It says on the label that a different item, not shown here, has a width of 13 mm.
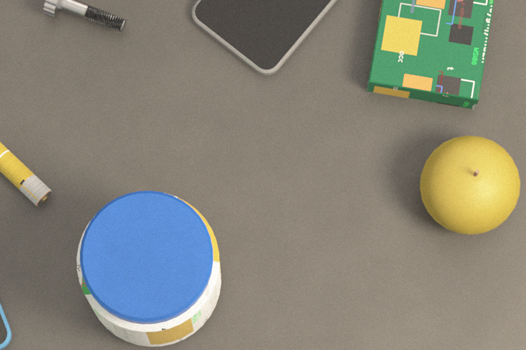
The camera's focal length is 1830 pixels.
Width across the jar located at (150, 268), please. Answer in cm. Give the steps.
Depth ≈ 113.2 cm
Opposite edges: (85, 294), (216, 242)
Span in the image = √((216 − 85)² + (294 − 242)²) = 141 px
True span = depth × span in the image ÷ focal length = 113.2 × 141 ÷ 1830 = 8.7 cm
